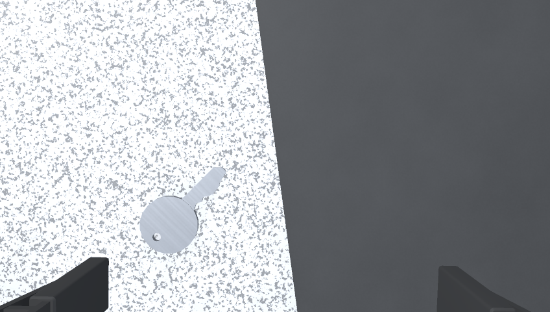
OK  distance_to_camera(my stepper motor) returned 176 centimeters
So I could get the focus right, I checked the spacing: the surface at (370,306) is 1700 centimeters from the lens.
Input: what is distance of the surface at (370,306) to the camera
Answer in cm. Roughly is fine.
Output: That 1700 centimeters doesn't fit this picture. I'd estimate 22 centimeters.
